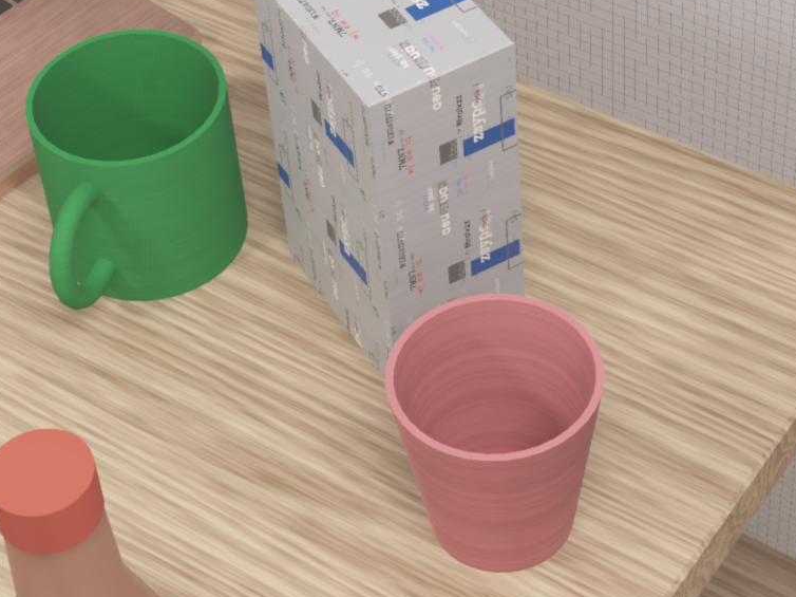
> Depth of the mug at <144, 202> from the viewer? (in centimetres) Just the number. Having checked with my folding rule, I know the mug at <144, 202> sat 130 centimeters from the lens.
130
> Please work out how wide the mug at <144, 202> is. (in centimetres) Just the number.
11.4
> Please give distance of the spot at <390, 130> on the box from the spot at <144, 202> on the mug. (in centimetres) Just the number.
20.5
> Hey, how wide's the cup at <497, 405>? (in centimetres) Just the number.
10.1
